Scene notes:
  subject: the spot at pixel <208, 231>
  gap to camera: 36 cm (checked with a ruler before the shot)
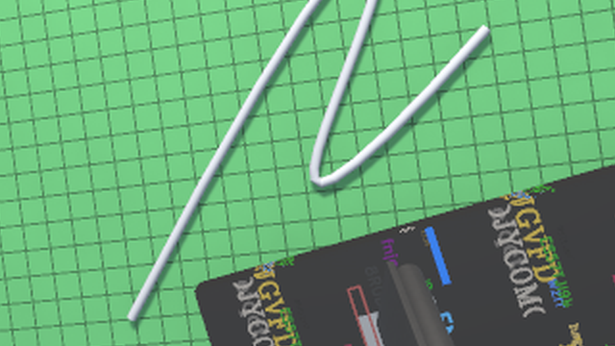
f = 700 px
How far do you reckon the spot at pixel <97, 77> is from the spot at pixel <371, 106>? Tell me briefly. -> Straight line: 14.1 cm.
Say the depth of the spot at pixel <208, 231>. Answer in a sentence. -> That's given as 36 cm.
